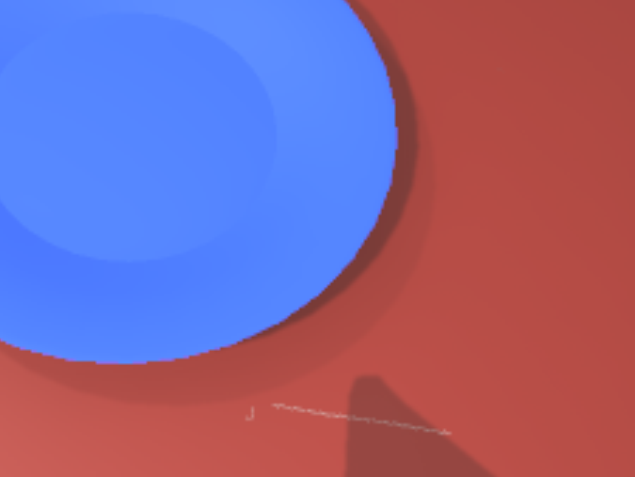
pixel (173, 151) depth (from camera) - 320 mm.
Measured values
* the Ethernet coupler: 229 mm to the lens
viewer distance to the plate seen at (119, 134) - 320 mm.
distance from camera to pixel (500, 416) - 301 mm.
